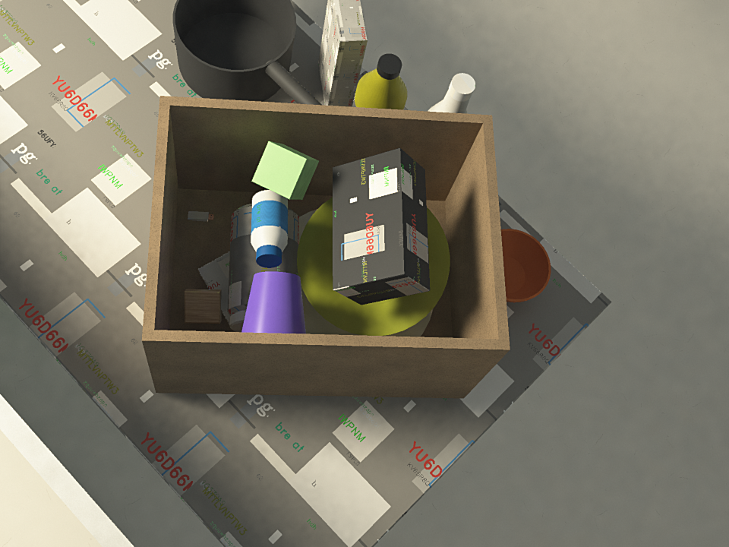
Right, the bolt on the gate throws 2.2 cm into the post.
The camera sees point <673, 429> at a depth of 219.4 cm.
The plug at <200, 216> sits 128.4 cm from the camera.
